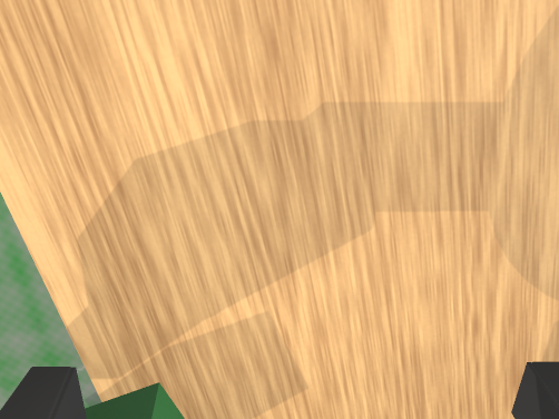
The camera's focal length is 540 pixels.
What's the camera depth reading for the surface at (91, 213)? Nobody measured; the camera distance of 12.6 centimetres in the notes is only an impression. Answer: 9.6 centimetres
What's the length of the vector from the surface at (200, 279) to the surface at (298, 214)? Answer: 2.3 centimetres
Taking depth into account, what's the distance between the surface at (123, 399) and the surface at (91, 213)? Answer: 4.4 centimetres
